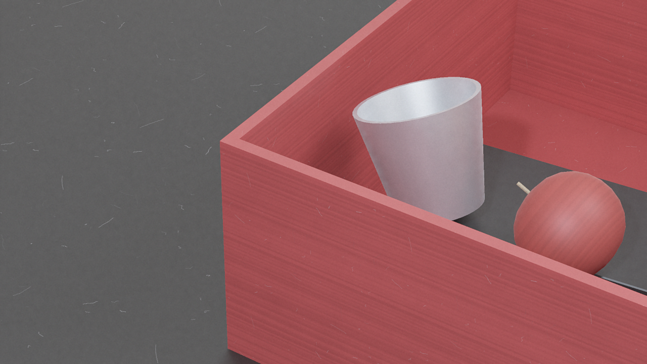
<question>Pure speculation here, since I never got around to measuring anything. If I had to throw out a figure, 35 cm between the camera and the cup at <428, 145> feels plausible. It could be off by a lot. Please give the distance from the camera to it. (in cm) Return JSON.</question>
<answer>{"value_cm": 100.1}</answer>
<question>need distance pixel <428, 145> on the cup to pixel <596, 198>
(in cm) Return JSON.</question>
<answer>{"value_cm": 11}</answer>
